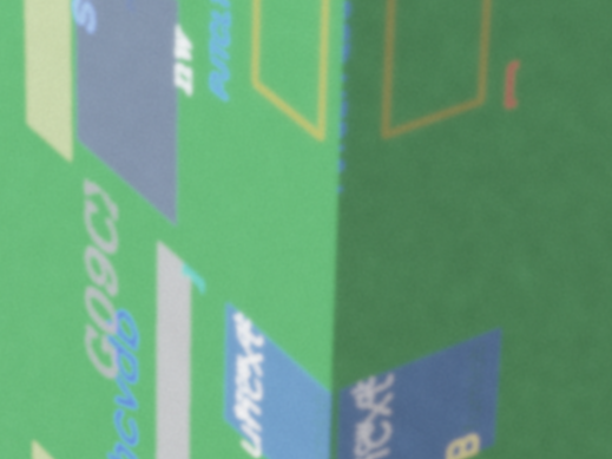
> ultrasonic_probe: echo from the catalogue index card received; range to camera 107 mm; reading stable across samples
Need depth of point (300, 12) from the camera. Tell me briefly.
Its depth is about 256 mm.
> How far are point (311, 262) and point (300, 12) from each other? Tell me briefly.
Looks like 18 mm.
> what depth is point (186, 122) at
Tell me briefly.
Its depth is about 273 mm.
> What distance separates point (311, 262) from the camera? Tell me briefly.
Close to 265 mm.
